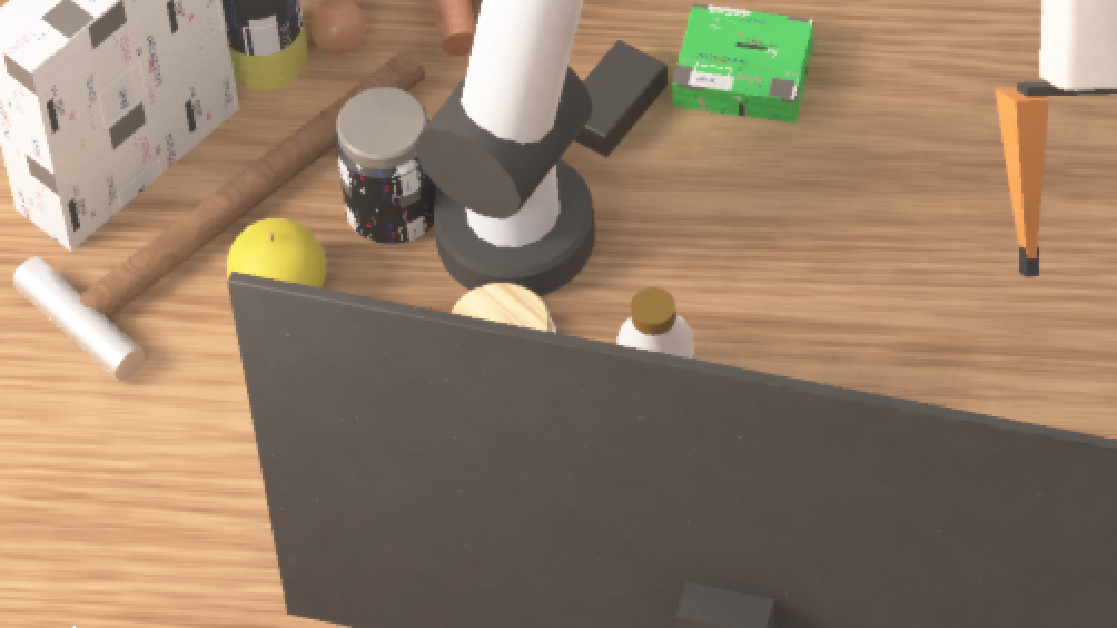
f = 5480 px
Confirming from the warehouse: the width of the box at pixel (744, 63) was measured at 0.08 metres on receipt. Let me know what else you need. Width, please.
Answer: The span of the box at pixel (744, 63) from edge to edge is 0.08 metres.
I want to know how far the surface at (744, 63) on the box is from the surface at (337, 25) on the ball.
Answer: Measured in 3D, the distance from the surface at (744, 63) on the box to the surface at (337, 25) on the ball is 0.26 metres.
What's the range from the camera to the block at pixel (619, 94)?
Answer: The camera sees the block at pixel (619, 94) at a depth of 3.43 metres.
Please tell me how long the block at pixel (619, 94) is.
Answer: The span of the block at pixel (619, 94) along its longest direction is 0.07 metres.
